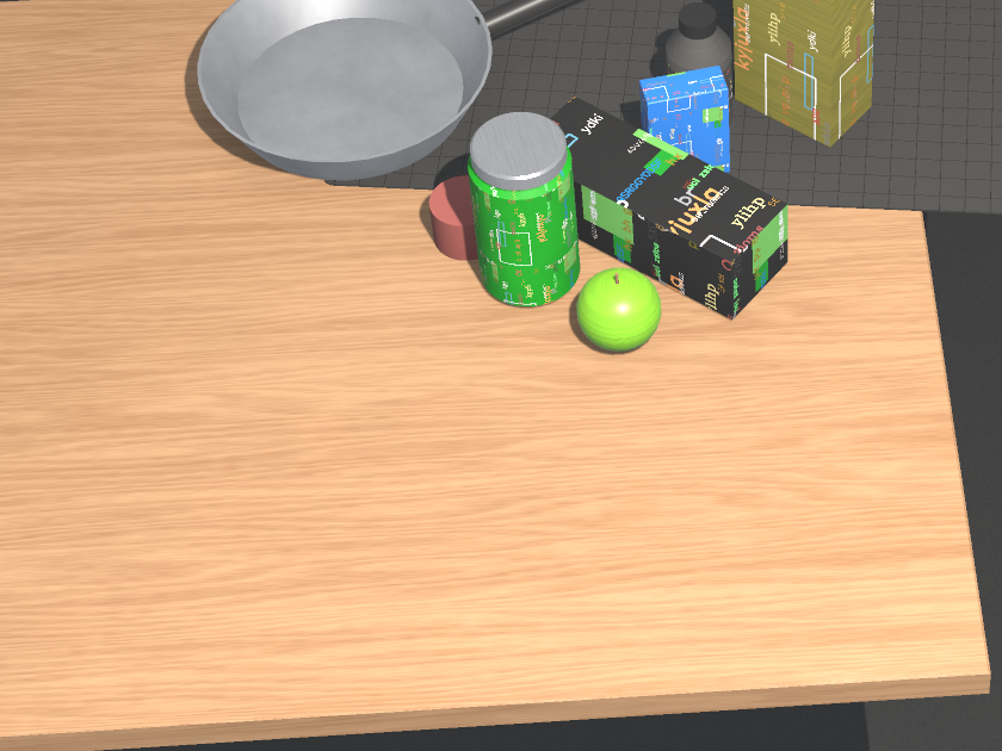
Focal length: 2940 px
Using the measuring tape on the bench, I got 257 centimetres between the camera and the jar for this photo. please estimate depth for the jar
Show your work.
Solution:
Depth ≈ 257.0 cm (as stated)
No estimate is needed, so the answer is 257.0 cm.
